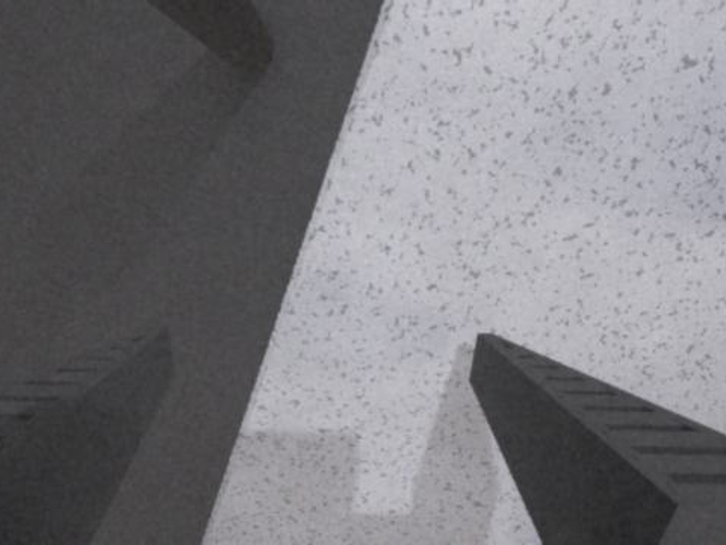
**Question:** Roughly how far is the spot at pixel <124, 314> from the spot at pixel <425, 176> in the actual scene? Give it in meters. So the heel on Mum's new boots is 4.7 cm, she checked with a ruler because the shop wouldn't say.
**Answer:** About 0.917 m

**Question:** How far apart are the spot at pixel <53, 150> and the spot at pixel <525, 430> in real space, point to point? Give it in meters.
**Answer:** About 0.93 m

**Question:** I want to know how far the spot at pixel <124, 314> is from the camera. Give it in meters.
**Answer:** About 0.807 m

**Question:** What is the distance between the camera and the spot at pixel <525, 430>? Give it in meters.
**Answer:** About 0.088 m

